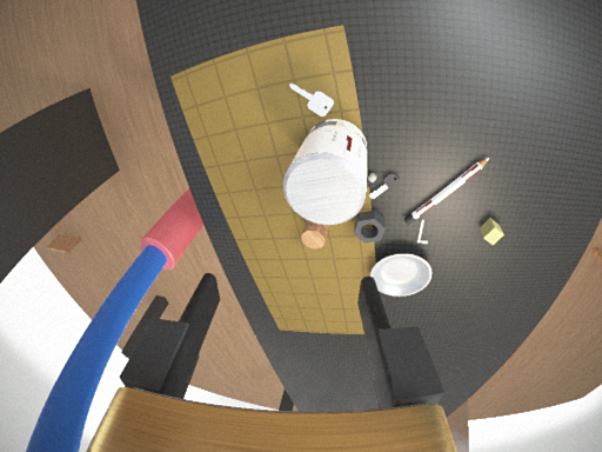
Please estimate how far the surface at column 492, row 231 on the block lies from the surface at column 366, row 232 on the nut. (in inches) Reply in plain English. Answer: Approximately 7.1 inches.
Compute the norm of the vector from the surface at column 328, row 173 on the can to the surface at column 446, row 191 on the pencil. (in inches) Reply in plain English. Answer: Roughly 7.2 inches.
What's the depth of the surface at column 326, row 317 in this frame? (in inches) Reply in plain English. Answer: Depth: 21.4 inches.
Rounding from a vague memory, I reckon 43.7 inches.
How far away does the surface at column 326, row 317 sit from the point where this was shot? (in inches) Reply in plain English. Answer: About 21.4 inches from the camera.
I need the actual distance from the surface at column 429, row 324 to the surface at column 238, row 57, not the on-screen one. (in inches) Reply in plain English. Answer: Around 22.2 inches, point to point.
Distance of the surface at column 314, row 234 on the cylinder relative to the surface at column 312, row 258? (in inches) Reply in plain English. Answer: roughly 3.6 inches
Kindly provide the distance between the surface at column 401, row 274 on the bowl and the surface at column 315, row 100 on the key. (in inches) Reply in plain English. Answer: Somewhere around 11.6 inches.
